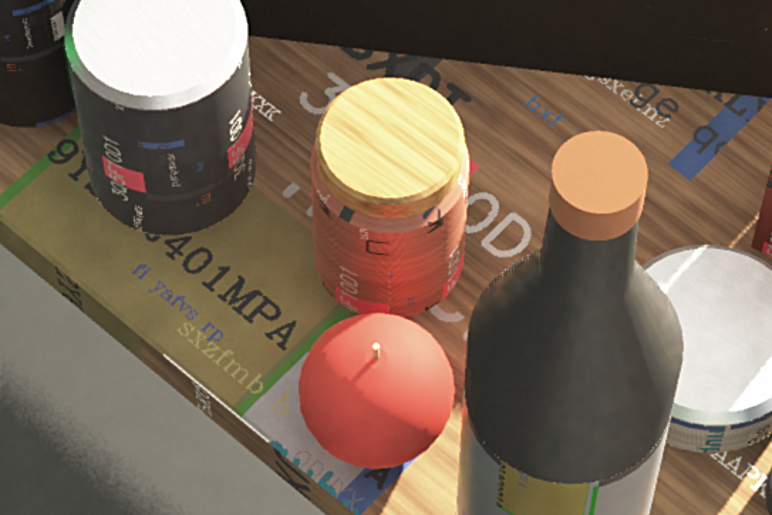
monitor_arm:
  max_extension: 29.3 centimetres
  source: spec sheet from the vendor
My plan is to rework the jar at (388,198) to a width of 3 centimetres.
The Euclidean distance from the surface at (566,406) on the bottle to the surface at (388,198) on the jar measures 18.3 centimetres.
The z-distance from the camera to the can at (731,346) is 110.9 centimetres.
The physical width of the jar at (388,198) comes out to 6.3 centimetres.
